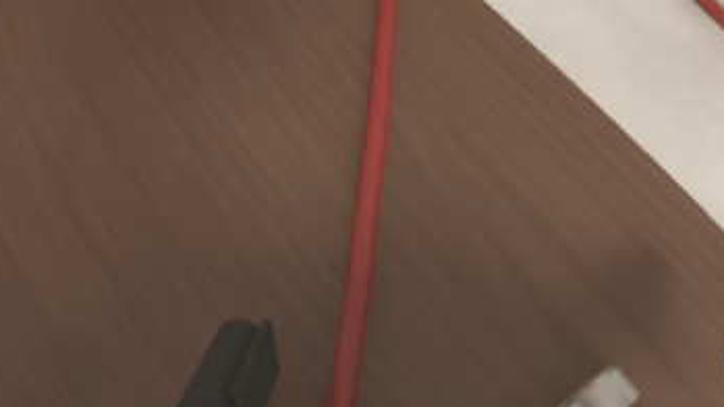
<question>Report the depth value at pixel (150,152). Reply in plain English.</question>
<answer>Measured from the camera, pixel (150,152) is 17.8 cm away.</answer>
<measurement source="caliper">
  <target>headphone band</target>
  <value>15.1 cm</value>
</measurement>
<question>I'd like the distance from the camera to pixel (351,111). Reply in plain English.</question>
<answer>The range from the camera to pixel (351,111) is 18.5 cm.</answer>
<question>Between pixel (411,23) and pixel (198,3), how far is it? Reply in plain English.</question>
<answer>The 3D distance between pixel (198,3) and pixel (411,23) comes to 7.1 cm.</answer>
